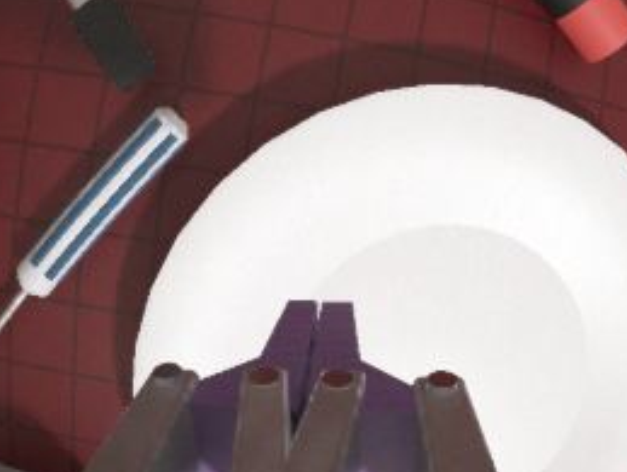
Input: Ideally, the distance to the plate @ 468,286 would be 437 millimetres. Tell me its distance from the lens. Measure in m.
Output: 0.199 m from the camera.
